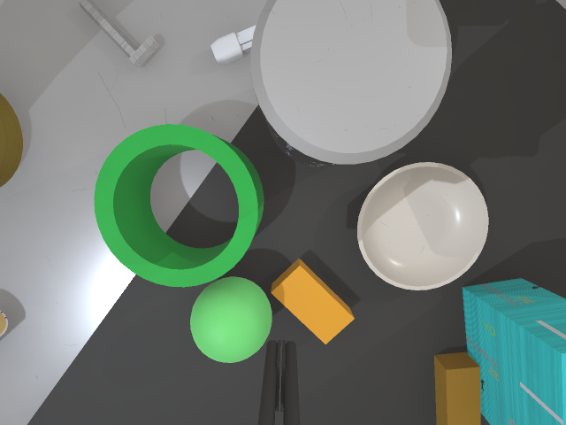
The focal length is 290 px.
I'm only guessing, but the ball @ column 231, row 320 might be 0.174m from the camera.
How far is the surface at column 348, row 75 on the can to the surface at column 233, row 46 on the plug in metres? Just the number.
0.125
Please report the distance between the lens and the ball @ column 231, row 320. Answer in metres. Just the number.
0.178
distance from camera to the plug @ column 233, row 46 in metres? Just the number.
0.195
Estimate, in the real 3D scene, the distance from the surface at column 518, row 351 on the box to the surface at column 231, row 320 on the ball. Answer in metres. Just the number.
0.178
